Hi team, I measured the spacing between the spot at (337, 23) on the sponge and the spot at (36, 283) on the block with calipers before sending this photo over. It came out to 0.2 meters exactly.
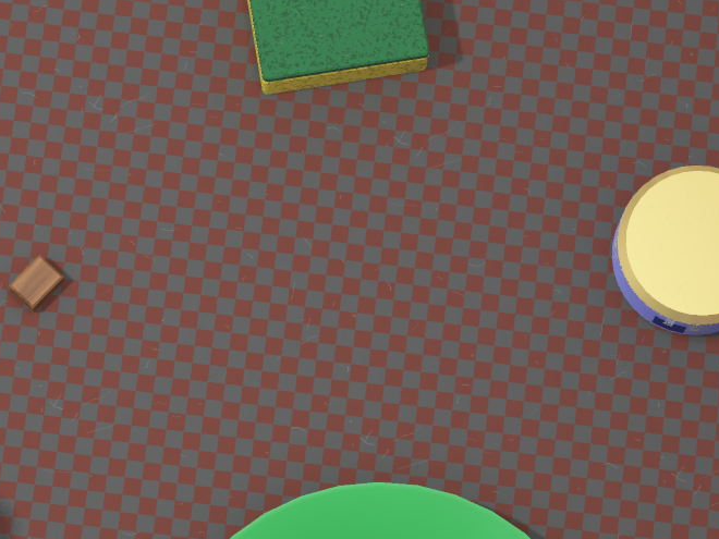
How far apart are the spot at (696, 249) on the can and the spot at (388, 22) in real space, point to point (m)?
0.2 meters

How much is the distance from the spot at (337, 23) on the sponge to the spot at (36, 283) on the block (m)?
0.2 meters

